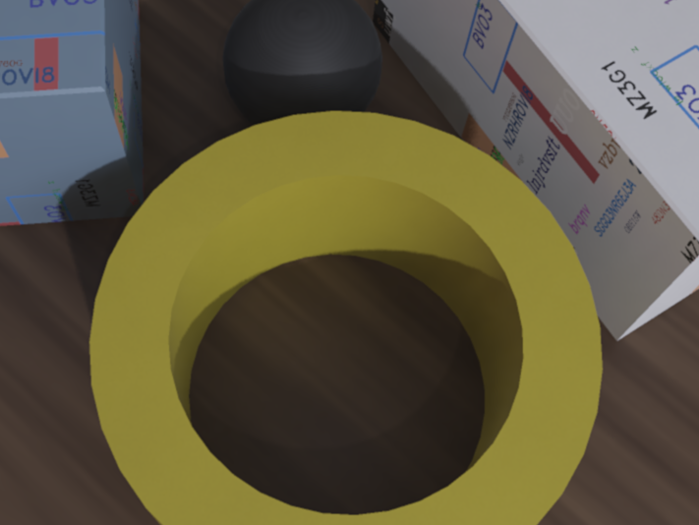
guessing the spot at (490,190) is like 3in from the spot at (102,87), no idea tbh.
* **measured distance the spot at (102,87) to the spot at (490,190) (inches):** 3.5
